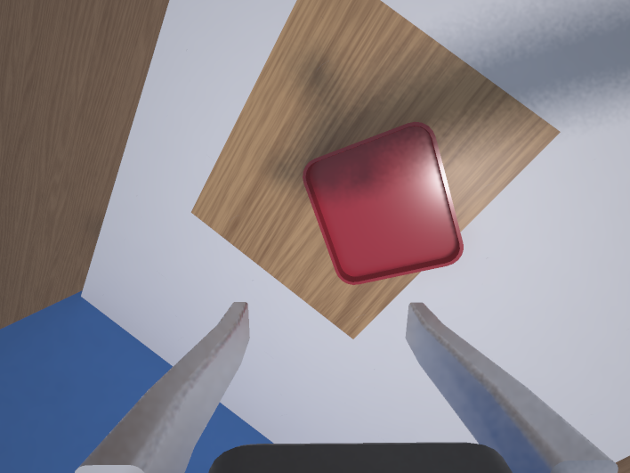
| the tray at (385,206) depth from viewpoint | 0.43 m |
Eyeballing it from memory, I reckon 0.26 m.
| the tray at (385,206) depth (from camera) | 0.43 m |
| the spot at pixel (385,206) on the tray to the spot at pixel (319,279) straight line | 0.16 m |
